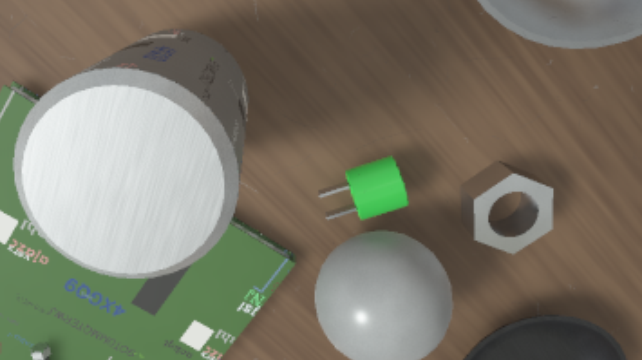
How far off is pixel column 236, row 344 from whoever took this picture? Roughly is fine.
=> The depth of pixel column 236, row 344 is 32 centimetres.
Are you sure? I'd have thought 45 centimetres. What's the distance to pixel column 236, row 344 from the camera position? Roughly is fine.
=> Measured from the camera, pixel column 236, row 344 is 32 centimetres away.
